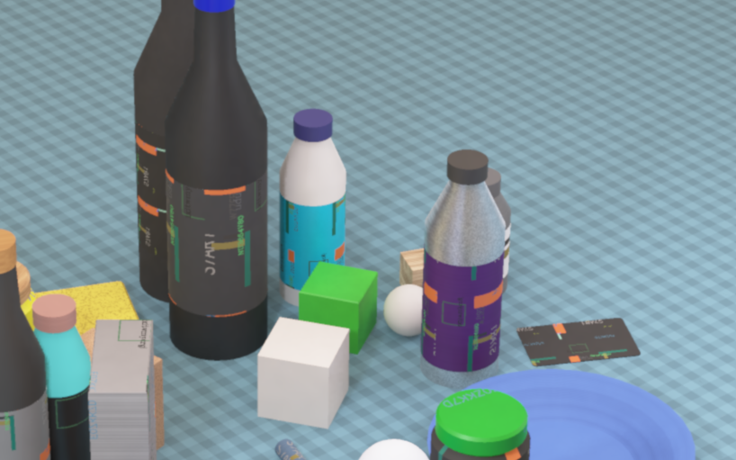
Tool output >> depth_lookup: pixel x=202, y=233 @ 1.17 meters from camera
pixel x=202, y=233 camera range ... 1.17 meters
